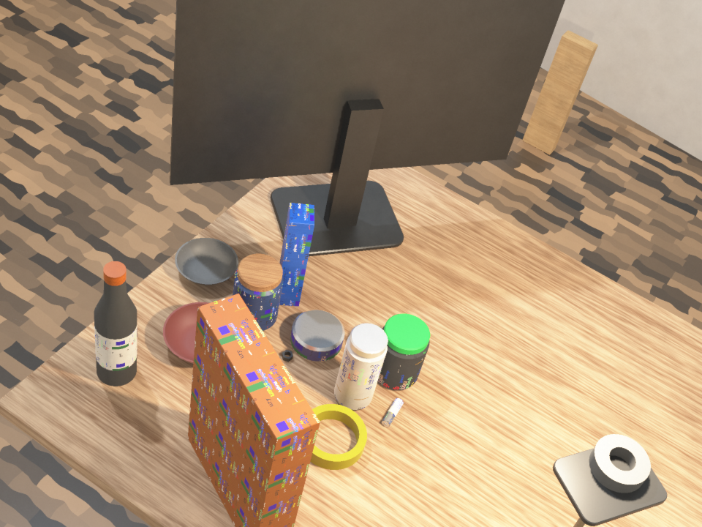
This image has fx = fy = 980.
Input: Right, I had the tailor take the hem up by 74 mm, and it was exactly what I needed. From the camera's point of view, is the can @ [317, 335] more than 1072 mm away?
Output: Yes
